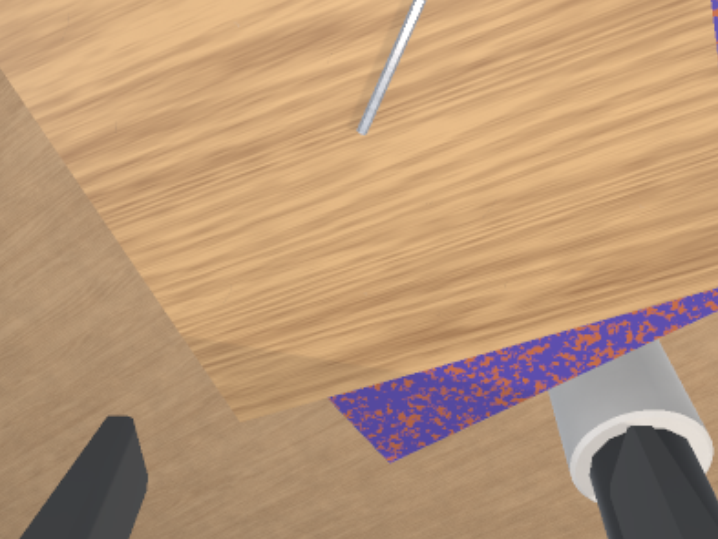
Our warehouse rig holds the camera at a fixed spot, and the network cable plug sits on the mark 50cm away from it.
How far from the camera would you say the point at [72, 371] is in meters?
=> 1.598
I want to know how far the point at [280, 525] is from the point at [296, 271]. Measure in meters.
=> 1.643
